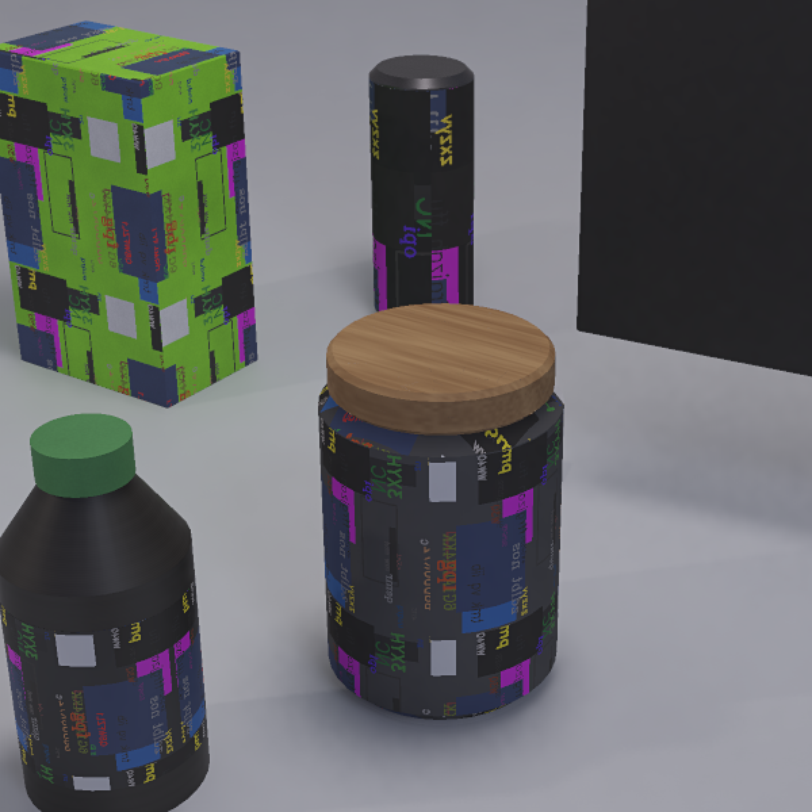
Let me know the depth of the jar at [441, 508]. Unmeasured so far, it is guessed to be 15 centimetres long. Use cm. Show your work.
True span ≈ 14.4 cm
Edge pixels: (441, 303), (441, 719)
Span in pixels = 719 - 303 = 416 px
Focal length ≈ 1710 px
Depth = focal length * true span / span in pixels = 1710 * 14.4 / 416 = 59.2 cm
